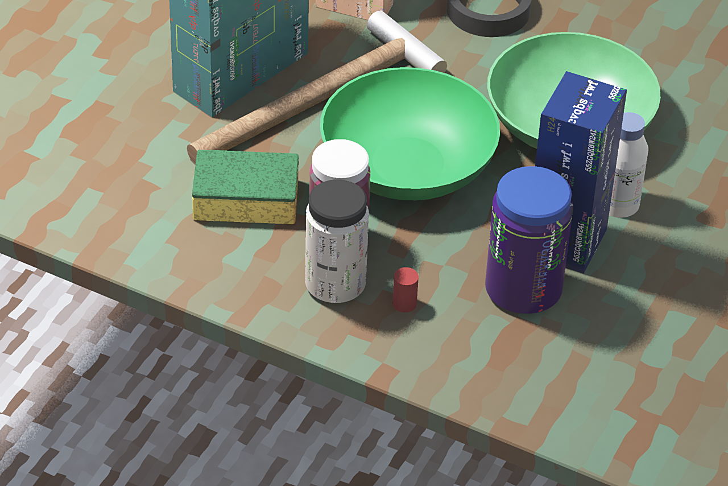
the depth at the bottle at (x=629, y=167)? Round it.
Approx. 8 feet

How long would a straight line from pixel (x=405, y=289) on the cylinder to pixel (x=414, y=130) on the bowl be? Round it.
Approx. 1 foot

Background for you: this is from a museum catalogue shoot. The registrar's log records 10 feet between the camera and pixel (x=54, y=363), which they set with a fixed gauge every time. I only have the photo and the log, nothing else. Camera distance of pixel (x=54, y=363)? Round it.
10 feet

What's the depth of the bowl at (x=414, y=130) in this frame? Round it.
Approx. 8 feet

